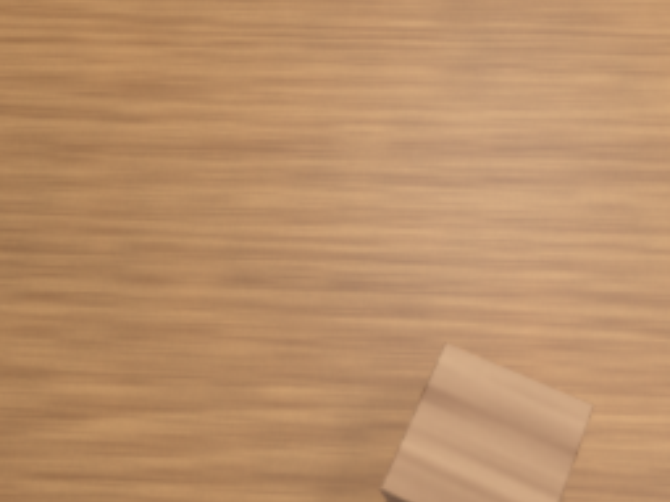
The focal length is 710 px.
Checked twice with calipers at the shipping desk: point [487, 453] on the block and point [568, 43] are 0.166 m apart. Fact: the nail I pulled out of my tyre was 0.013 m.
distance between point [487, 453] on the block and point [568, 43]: 0.166 m
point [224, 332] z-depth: 0.235 m
